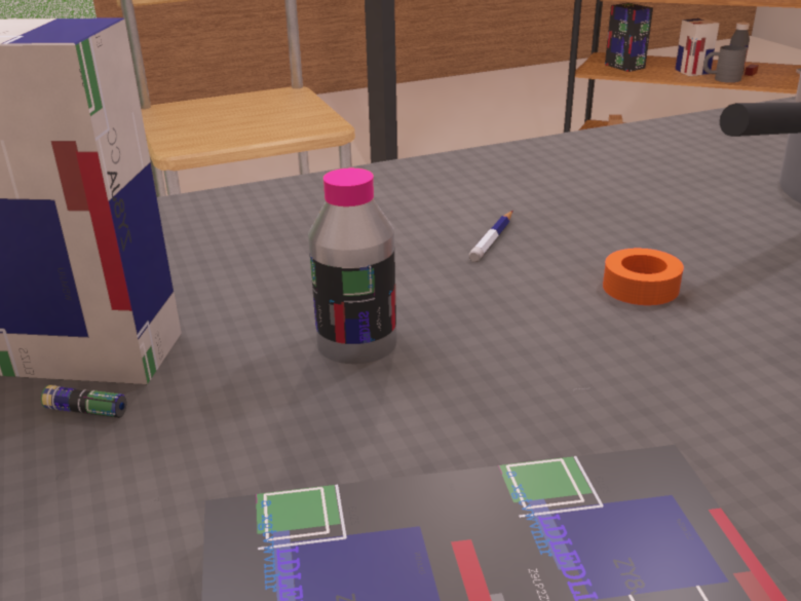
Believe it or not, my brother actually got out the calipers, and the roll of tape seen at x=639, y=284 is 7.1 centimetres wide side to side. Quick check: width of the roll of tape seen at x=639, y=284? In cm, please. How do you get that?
Physical size = 7.1 cm (from the question)
So the width is 7.1 cm.
